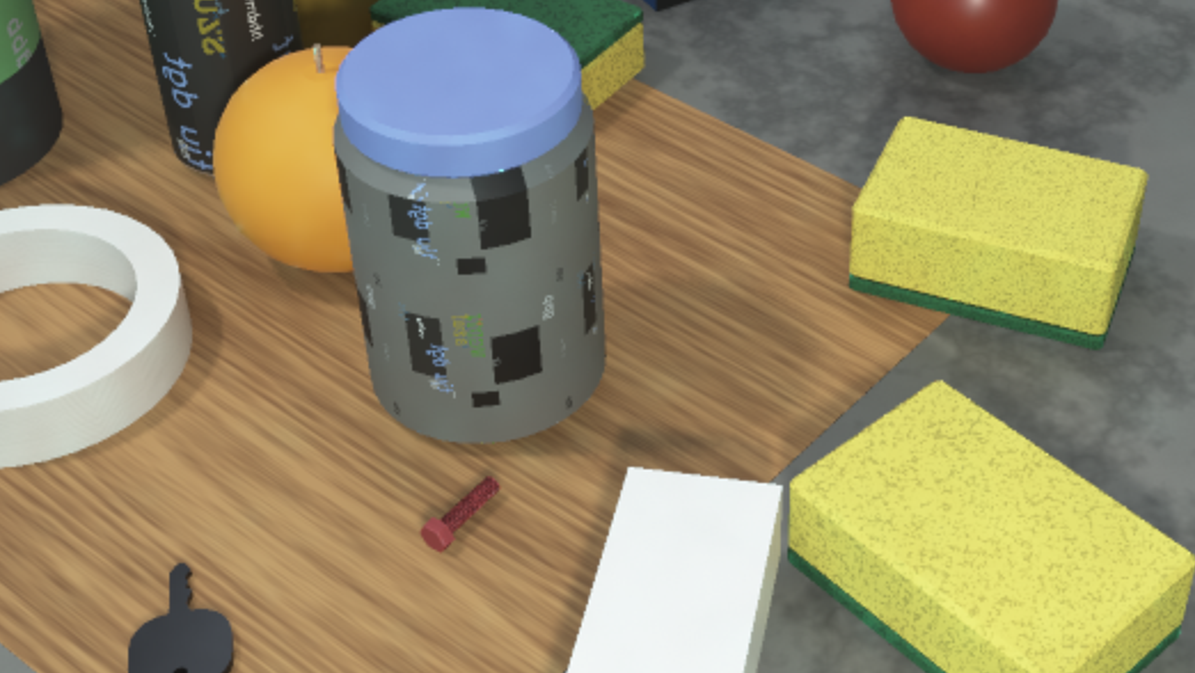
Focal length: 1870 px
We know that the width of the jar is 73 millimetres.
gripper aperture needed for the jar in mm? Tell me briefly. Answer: 73 millimetres wide.
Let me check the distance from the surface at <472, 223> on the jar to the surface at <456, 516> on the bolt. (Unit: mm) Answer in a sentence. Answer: It comes to 94 millimetres.
